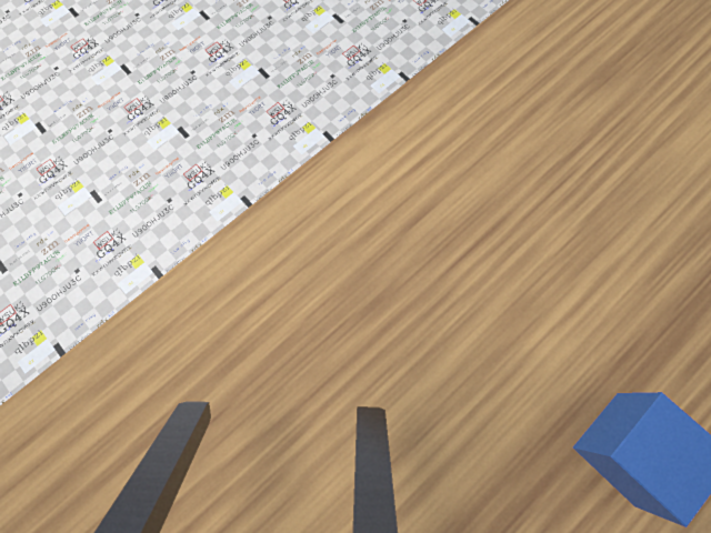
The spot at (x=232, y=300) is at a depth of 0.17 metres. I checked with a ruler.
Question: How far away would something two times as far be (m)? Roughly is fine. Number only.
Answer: 0.34

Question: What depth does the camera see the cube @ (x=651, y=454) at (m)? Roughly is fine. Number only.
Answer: 0.13

